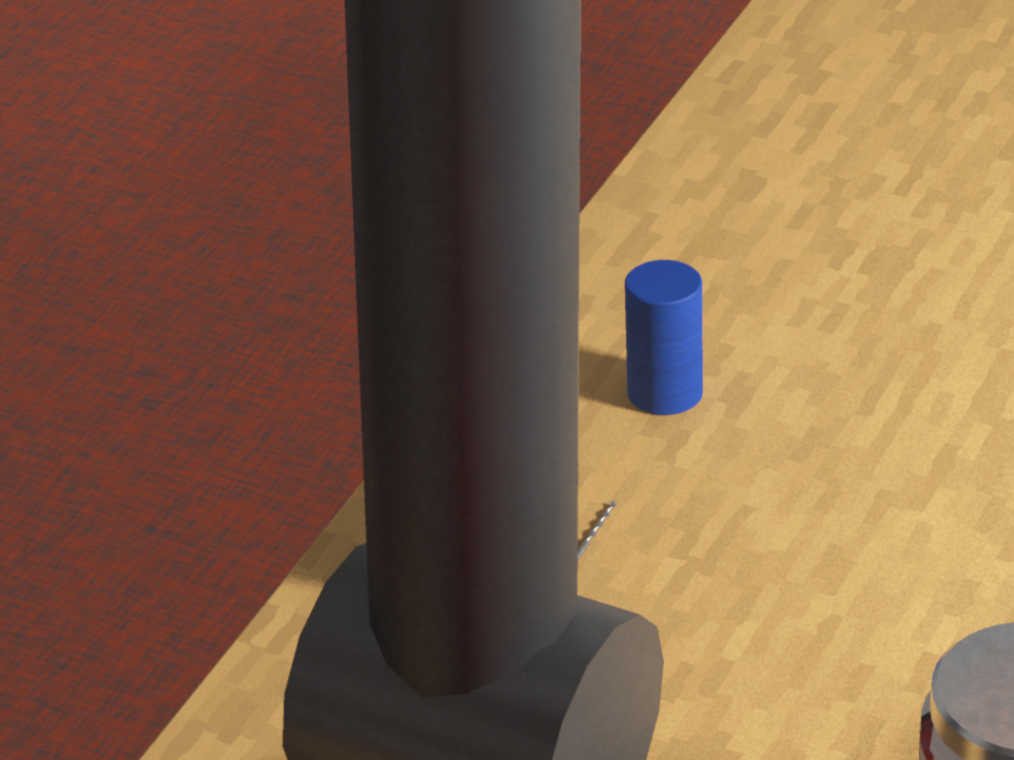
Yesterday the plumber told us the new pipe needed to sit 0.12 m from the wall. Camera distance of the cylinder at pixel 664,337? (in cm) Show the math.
True size ≈ 7.5 cm
Endpoints: (663, 260), (663, 415)
Size in pixels = 415 − 260 = 155 px
Focal length ≈ 3130 px
Distance = focal length × true size ÷ size in pixels = 3130 × 7.5 ÷ 155 = 151.5 cm
